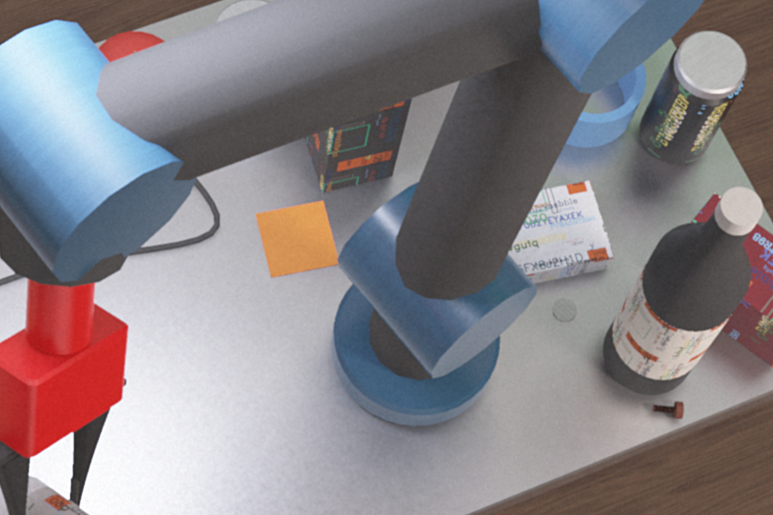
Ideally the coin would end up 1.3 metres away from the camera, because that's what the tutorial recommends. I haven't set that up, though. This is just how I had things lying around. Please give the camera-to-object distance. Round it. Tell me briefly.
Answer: It's 1.7 metres away.
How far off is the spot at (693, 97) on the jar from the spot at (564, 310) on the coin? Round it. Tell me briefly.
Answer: ~0.2 metres
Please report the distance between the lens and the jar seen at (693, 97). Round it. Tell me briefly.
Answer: Its depth is about 1.7 metres.
